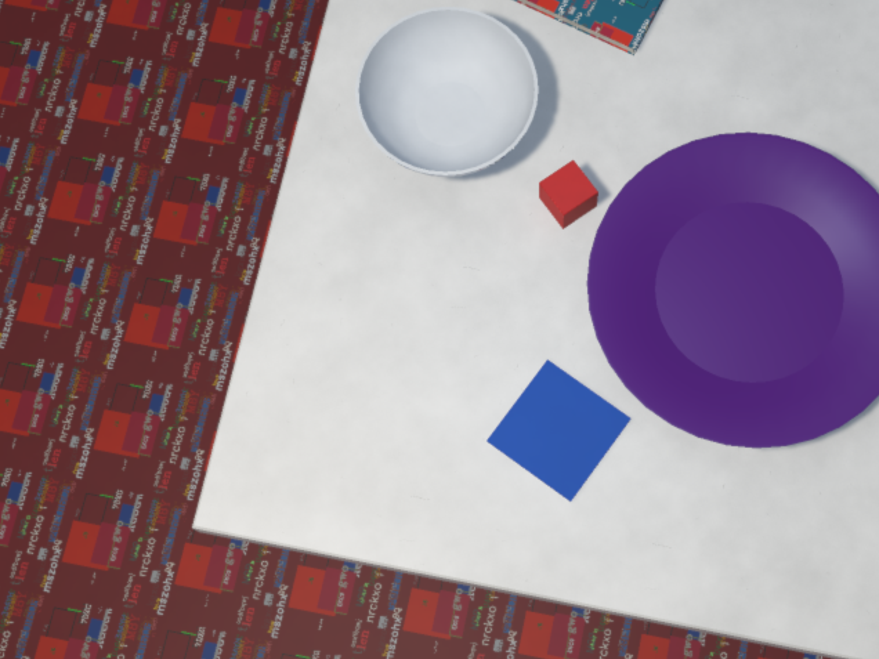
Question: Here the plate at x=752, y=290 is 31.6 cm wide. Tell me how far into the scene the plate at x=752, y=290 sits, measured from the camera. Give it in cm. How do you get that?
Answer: Real span ≈ 31.6 cm (given)
Edges: (637, 174), (867, 405)
Span in the image = sqrt((867 - 637)^2 + (405 - 174)^2) = 326 px
Focal length ≈ 1460 px
Depth = focal length * real span / span in the image = 1460 * 31.6 / 326 = 141.5 cm
